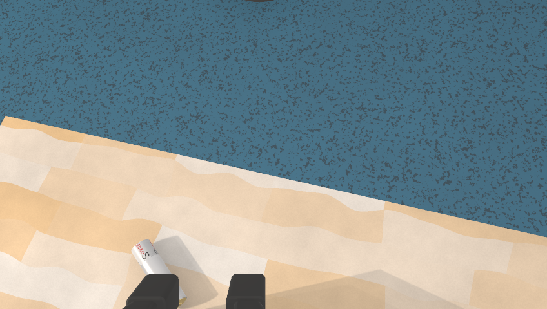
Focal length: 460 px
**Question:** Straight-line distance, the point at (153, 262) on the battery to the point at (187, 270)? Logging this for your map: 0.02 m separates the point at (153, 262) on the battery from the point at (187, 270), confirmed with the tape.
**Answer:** 0.02 m

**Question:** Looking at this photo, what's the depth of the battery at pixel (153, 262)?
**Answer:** 0.255 m

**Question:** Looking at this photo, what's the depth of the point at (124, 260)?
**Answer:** 0.269 m

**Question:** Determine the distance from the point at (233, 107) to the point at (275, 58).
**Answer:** 0.046 m

